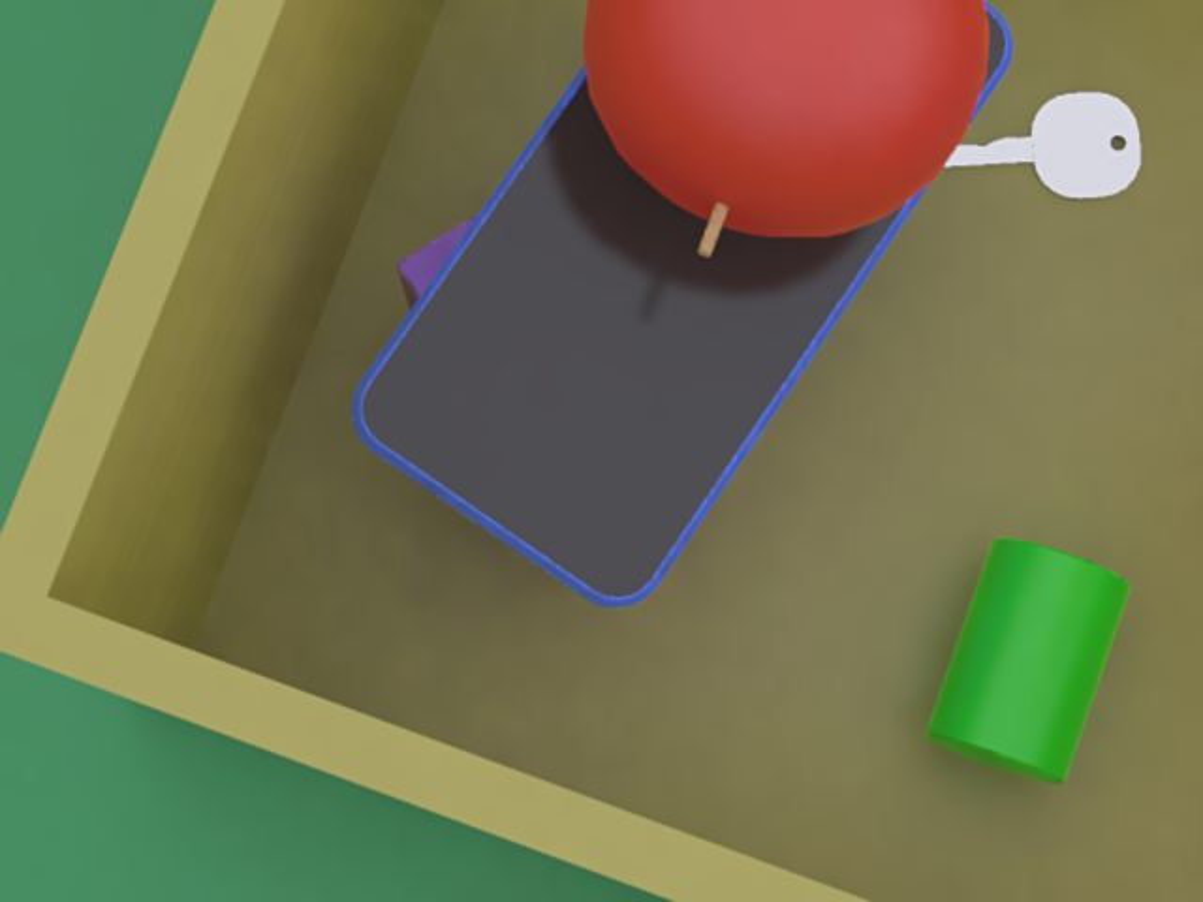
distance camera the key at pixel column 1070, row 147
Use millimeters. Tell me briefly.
Depth: 652 mm.

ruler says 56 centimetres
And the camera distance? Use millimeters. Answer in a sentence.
The depth is 560 mm.

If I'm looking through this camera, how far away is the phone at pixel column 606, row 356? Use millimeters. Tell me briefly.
486 mm from the camera.

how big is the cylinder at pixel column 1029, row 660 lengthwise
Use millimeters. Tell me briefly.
43 mm.

